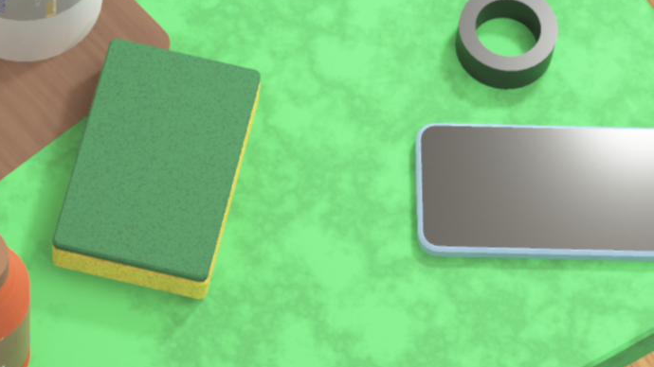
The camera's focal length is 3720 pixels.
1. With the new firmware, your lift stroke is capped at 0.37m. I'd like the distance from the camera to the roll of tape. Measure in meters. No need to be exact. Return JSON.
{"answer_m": 1.8}
